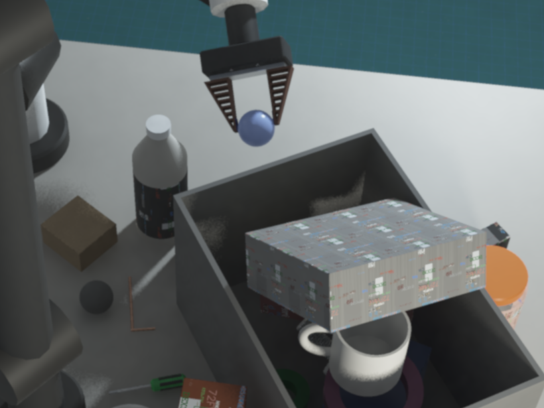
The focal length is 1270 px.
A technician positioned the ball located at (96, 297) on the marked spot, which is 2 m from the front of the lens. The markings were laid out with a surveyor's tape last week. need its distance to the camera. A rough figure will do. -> 2 m
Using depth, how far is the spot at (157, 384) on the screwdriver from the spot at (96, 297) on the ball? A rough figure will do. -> ~0.2 m
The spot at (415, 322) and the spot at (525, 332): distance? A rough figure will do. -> ~0.2 m
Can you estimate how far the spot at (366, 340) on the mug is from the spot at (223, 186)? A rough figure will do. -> ~0.3 m
